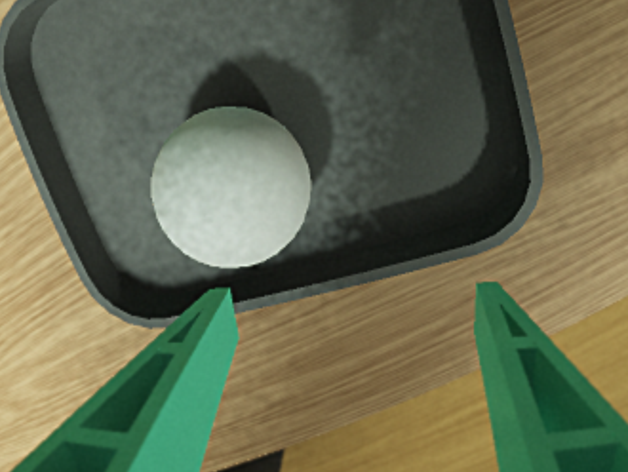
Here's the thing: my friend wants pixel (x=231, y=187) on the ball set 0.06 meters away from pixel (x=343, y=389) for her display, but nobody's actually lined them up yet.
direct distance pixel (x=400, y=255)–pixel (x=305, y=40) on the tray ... 0.09 meters
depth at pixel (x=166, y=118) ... 0.22 meters
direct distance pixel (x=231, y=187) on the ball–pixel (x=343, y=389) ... 0.14 meters
